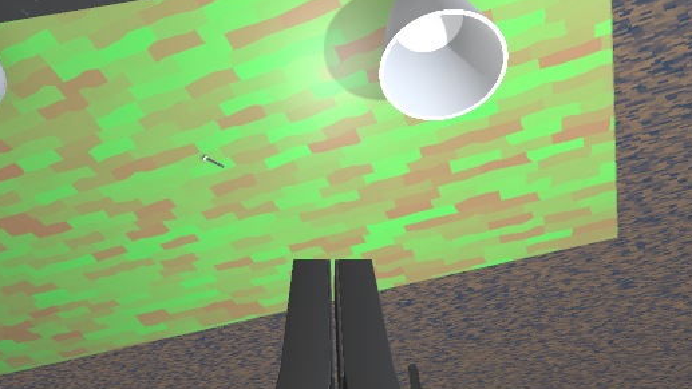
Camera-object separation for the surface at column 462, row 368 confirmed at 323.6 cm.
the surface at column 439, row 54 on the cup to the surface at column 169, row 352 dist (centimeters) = 293.3
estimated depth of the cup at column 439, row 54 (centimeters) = 53.8
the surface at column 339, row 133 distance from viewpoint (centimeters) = 62
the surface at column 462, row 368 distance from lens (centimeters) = 323.6
